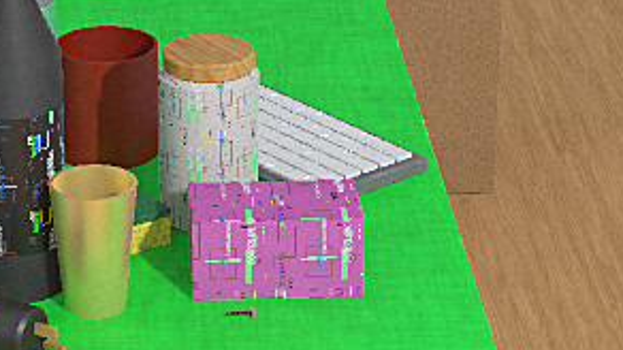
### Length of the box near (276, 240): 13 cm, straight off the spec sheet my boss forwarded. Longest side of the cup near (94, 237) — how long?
11 cm

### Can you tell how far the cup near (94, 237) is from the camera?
193 cm

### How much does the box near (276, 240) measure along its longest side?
13 cm

